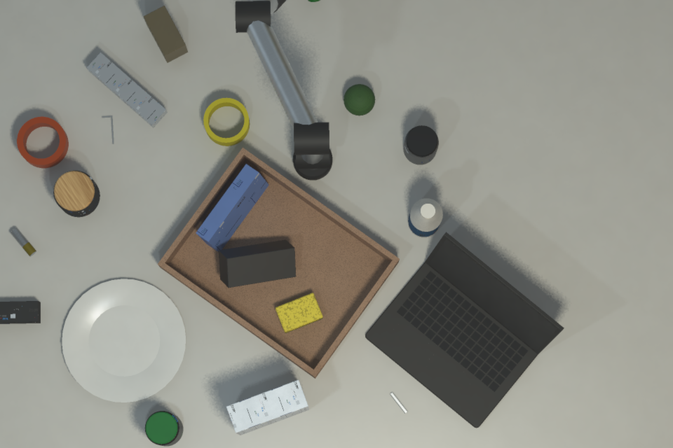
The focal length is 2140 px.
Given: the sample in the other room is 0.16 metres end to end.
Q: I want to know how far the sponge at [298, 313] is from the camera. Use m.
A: The distance between the lens and the sponge at [298, 313] is 4.45 metres.
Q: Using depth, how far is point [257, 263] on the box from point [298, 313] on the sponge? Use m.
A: The Euclidean distance from point [257, 263] on the box to point [298, 313] on the sponge measures 0.14 metres.
